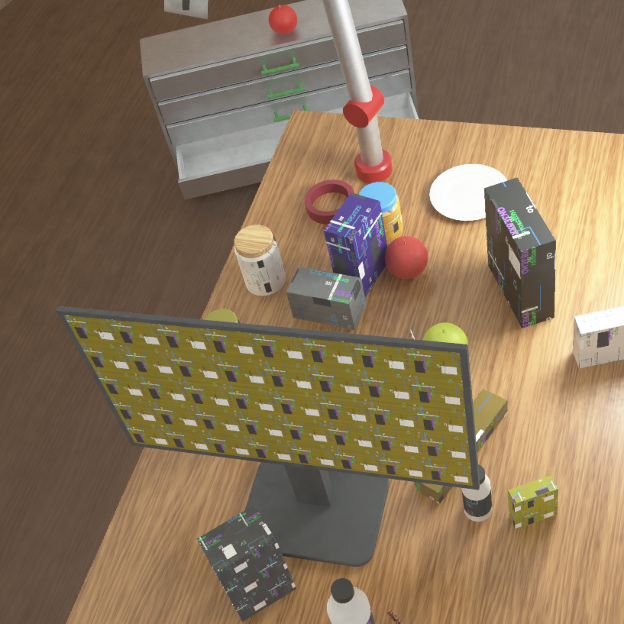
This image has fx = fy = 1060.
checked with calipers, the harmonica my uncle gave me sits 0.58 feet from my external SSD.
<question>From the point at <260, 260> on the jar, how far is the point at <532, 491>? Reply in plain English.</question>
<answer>About 2 feet apart.</answer>
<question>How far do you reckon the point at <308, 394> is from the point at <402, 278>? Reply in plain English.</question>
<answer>Around 2 feet, point to point.</answer>
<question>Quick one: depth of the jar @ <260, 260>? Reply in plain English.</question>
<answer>I'd estimate 6 feet.</answer>
